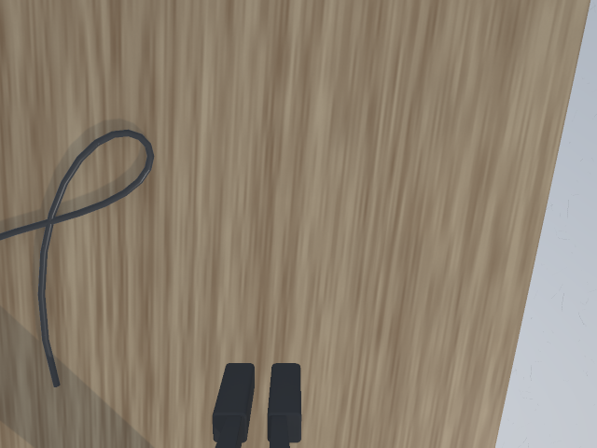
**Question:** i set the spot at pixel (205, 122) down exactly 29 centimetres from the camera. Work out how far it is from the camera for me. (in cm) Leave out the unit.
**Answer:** 29

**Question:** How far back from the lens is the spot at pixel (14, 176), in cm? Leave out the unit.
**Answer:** 29.9

